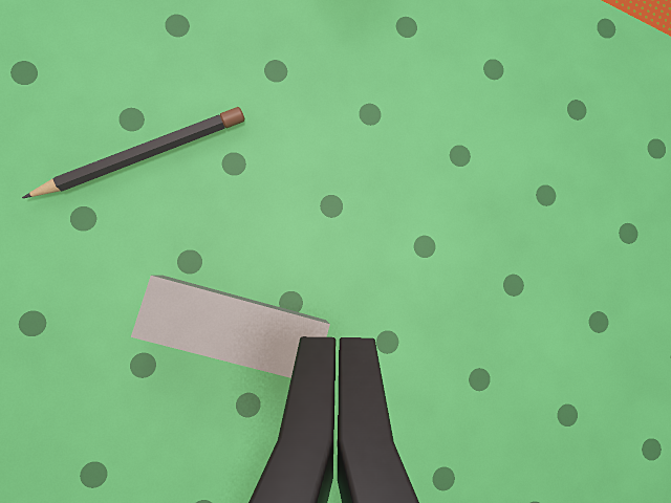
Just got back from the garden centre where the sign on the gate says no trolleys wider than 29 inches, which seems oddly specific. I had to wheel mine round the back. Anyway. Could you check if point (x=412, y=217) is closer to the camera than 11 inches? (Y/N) Y
